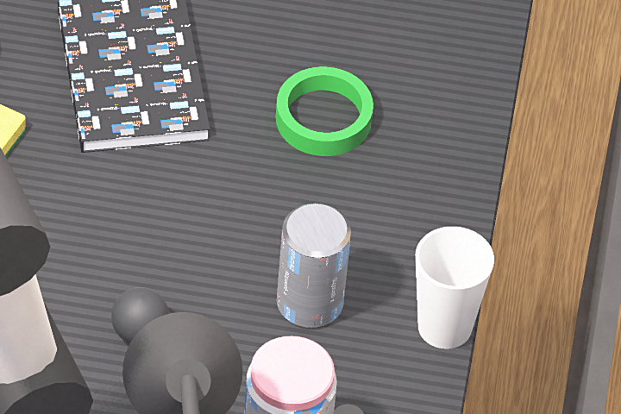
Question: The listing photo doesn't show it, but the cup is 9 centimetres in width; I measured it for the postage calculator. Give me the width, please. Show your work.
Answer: Real size ~ 9.0 cm (as stated)
So the width is 9.0 cm.
